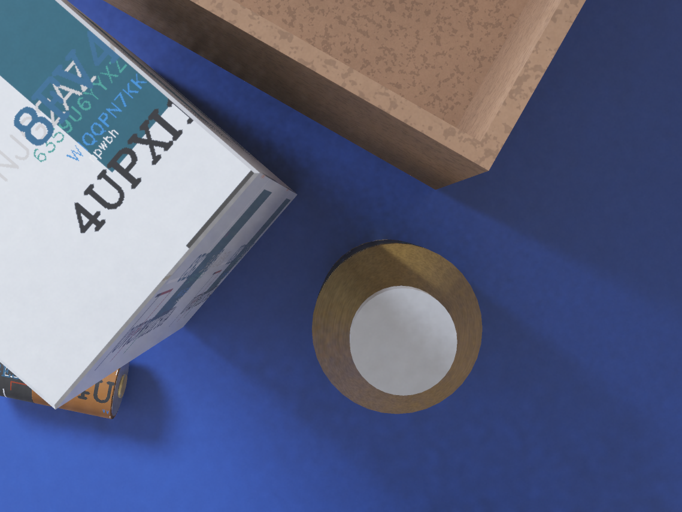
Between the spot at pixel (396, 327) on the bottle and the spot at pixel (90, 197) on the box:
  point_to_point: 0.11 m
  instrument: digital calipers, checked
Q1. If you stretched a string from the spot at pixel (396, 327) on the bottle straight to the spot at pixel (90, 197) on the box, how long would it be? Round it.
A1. 0.11 m

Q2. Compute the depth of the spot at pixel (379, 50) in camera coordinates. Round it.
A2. 0.47 m

